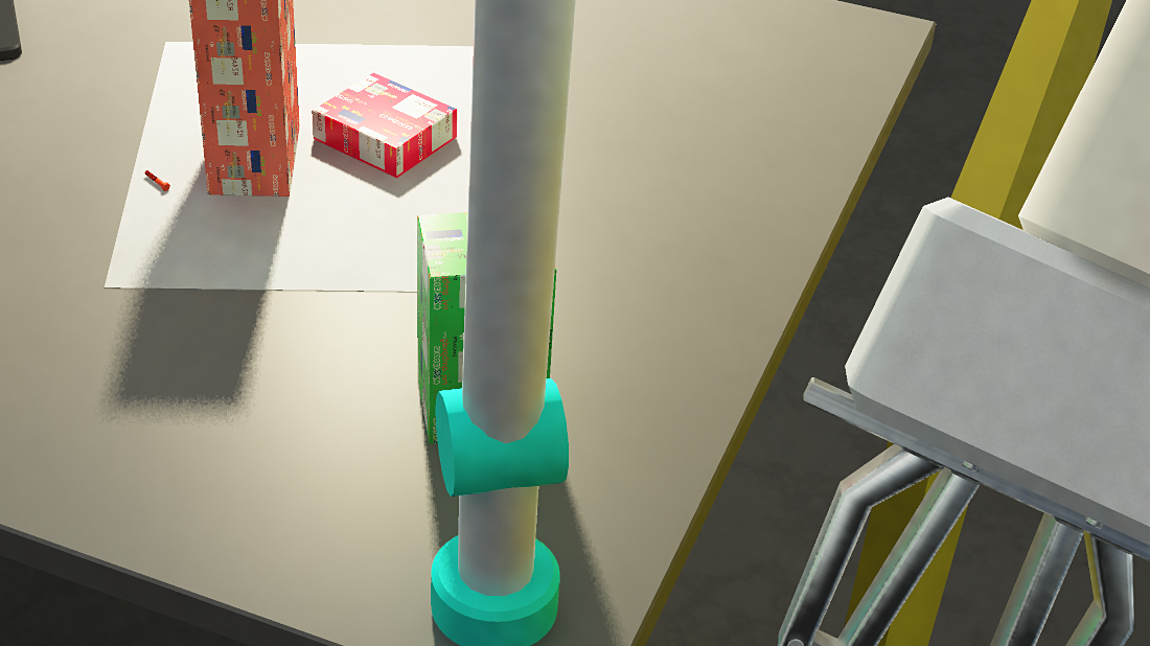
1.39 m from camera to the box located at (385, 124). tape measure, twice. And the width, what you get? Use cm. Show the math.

Distance ~ 139.0 cm (as stated)
Edges: (329, 100), (439, 148)
Size in the image = sqrt((439 - 329)**2 + (148 - 100)**2) = 120 px
Focal length ~ 1770 px
Actual size = distance * size in the image / focal length = 139.0 * 120 / 1770 = 9.4 cm
